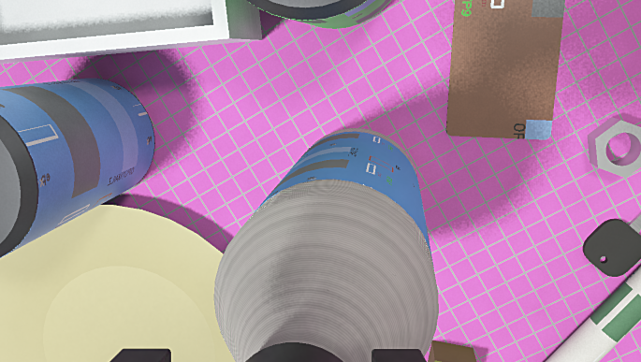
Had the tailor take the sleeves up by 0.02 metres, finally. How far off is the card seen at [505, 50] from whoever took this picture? 0.308 metres
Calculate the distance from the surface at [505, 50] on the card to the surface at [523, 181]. 0.069 metres
